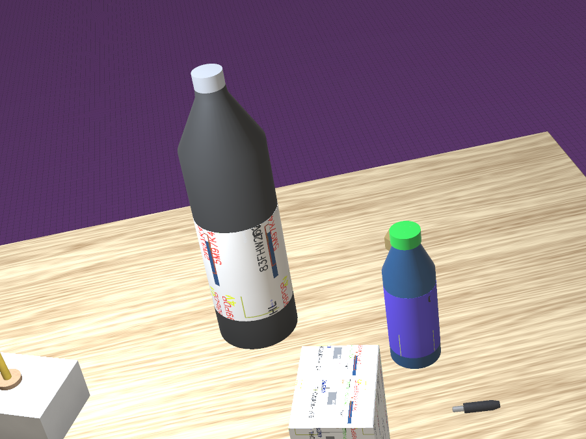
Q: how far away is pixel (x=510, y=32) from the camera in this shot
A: 376.4 centimetres
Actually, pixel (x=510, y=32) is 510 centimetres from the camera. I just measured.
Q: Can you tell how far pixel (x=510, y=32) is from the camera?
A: 510 centimetres
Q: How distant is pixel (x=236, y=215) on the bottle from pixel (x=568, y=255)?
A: 54.7 centimetres
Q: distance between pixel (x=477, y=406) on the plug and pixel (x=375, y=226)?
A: 45.5 centimetres
